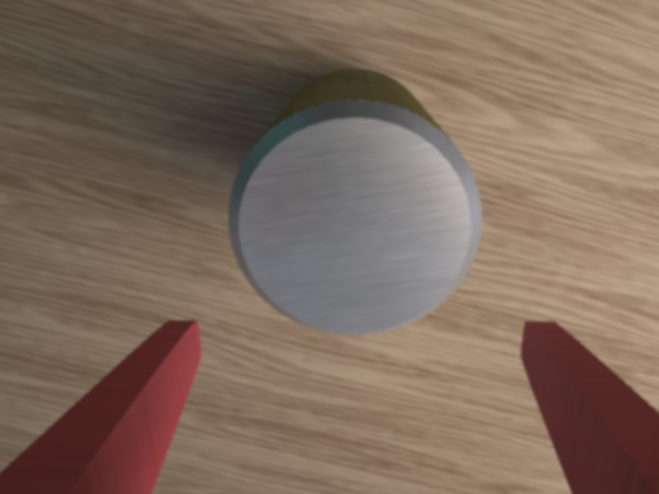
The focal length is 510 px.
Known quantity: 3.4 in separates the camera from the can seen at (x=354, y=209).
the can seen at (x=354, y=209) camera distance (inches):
3.4
